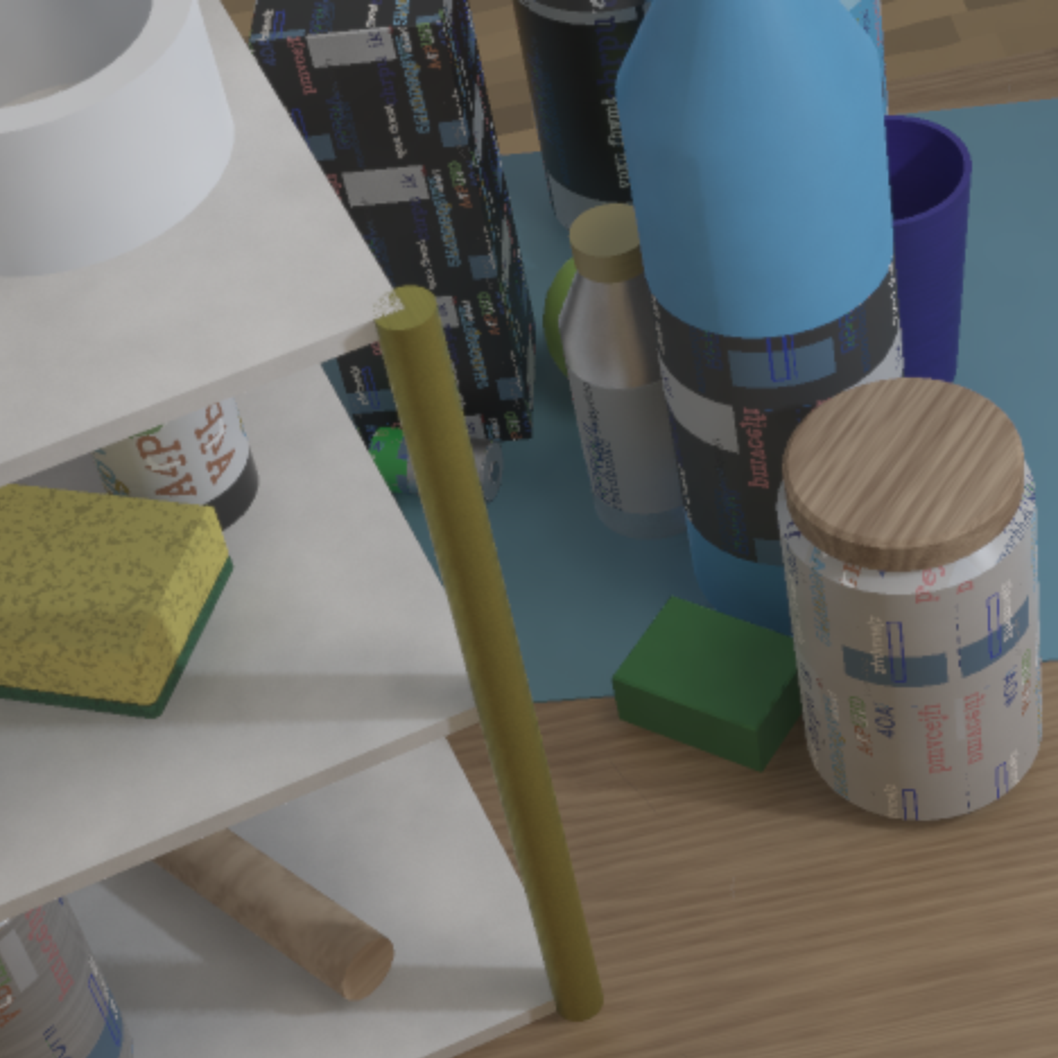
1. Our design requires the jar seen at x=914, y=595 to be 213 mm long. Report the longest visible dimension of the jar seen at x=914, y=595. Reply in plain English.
Along its longest axis, the jar seen at x=914, y=595 measures 159 mm.
